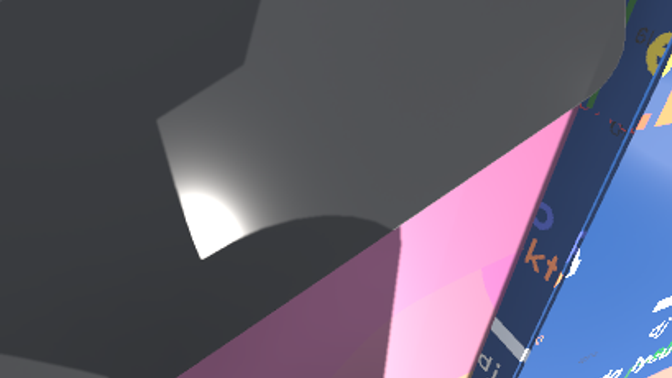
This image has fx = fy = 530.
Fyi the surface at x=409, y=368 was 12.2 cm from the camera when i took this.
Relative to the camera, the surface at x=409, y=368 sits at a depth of 12.2 cm.
